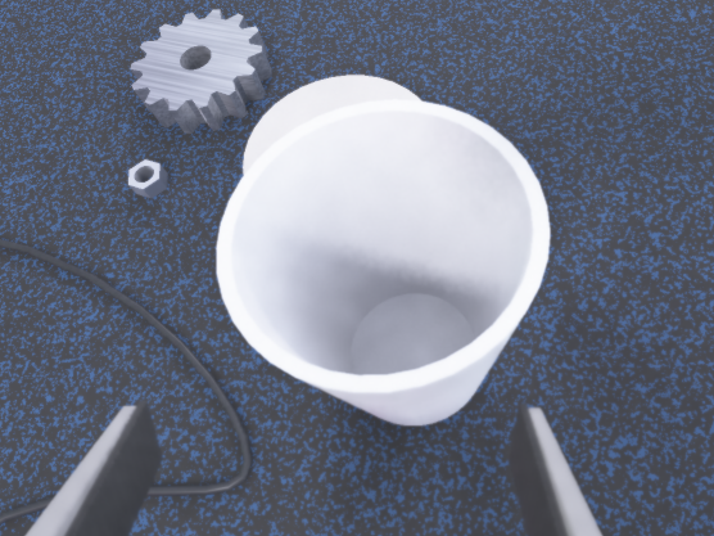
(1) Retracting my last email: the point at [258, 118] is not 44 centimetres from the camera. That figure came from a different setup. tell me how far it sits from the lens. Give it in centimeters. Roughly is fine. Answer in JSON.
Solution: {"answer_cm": 24}
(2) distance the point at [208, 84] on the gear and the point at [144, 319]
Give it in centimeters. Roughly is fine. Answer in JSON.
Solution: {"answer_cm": 10}
